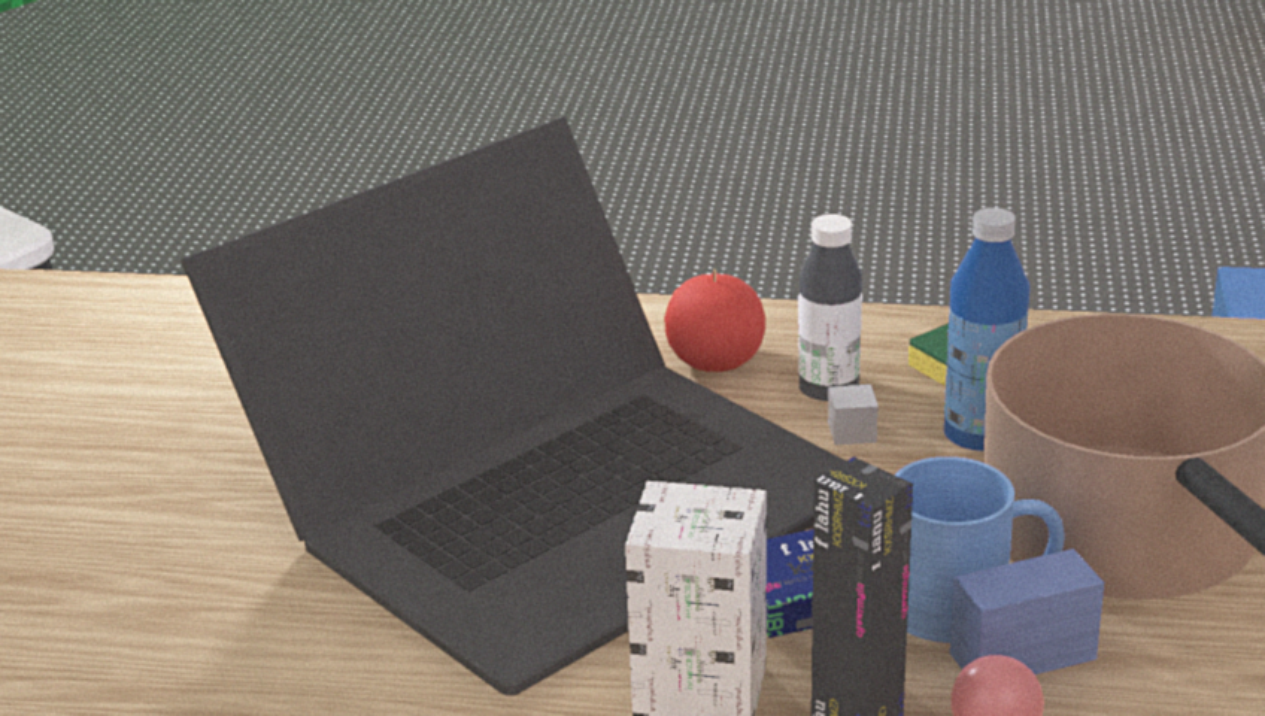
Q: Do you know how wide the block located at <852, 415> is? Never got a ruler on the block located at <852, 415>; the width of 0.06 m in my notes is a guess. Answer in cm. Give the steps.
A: Depth ≈ 158.9 cm
Endpoints: (828, 414), (876, 414)
Apparent size = 876 − 828 = 48 px
Focal length ≈ 2080 px
Physical size = depth × apparent size ÷ focal length = 158.9 × 48 ÷ 2080 = 3.7 cm
